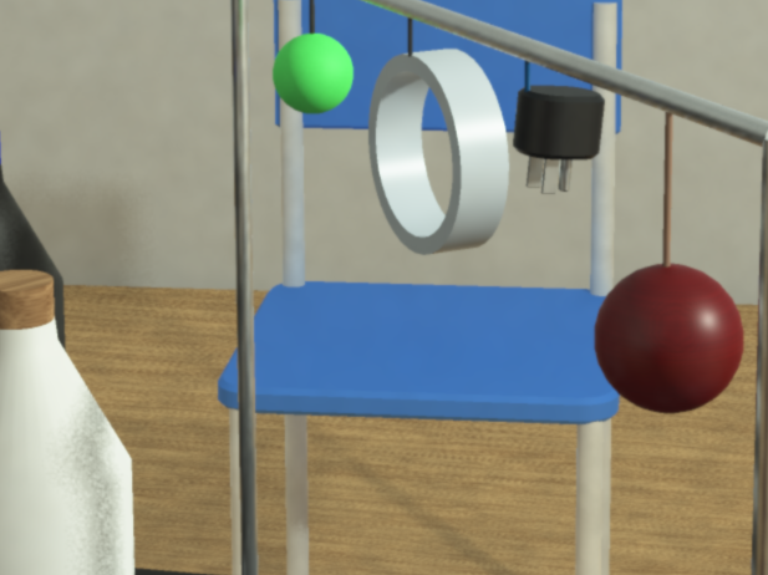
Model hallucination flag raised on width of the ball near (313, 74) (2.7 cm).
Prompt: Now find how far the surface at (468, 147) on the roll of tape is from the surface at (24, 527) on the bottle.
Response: 26.3 cm.

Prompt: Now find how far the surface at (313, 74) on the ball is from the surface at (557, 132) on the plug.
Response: 21.7 cm.

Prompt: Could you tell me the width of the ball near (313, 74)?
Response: 3.8 cm.

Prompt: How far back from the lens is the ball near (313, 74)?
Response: 121.6 cm.

